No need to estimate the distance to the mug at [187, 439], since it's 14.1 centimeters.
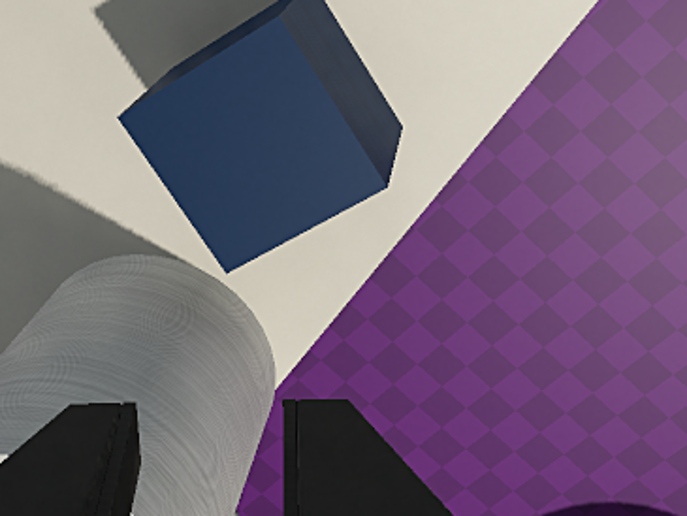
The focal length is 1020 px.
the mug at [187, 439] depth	14.1 centimeters
